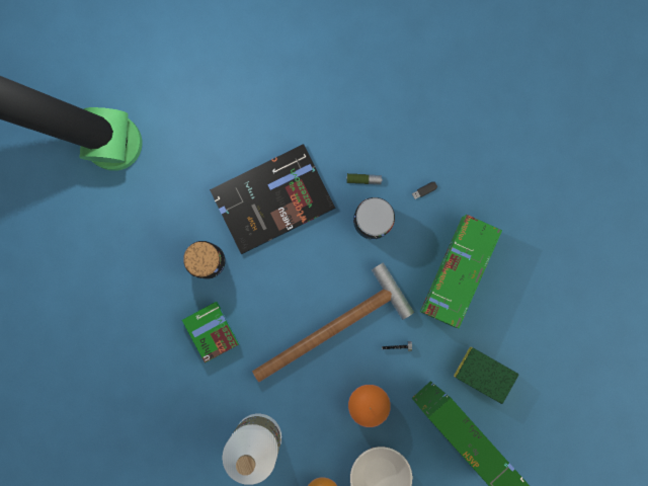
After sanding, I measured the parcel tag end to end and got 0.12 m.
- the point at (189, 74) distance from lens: 1.92 m
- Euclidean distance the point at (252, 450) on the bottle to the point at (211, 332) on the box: 0.32 m
